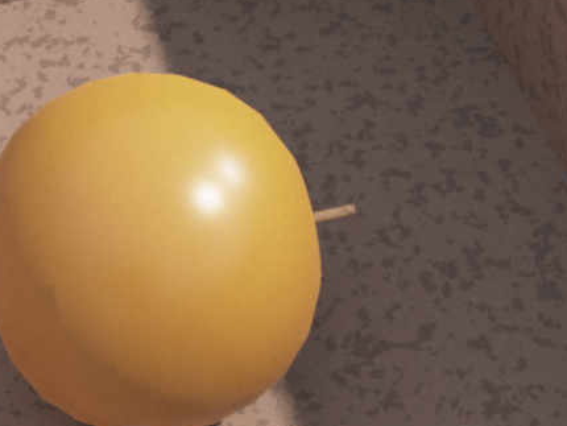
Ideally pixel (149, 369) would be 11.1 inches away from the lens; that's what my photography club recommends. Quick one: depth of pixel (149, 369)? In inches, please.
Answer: approx. 11.8 inches
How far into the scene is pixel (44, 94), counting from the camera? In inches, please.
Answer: approx. 16.4 inches
